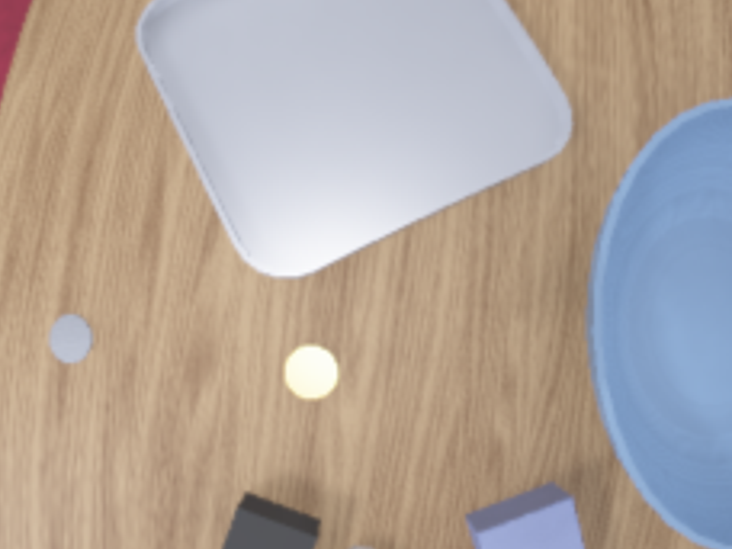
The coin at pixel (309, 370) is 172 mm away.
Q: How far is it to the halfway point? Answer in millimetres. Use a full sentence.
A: It works out to 86 mm.
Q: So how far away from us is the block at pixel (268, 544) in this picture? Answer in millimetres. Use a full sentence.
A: The range from the camera to the block at pixel (268, 544) is 151 mm.
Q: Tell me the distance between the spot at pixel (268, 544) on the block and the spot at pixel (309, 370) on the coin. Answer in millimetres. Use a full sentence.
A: In the real scene, the spot at pixel (268, 544) on the block and the spot at pixel (309, 370) on the coin are separated by 54 mm, point to point.
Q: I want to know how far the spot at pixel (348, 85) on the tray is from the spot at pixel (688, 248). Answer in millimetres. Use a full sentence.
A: The 3D distance between the spot at pixel (348, 85) on the tray and the spot at pixel (688, 248) comes to 127 mm.
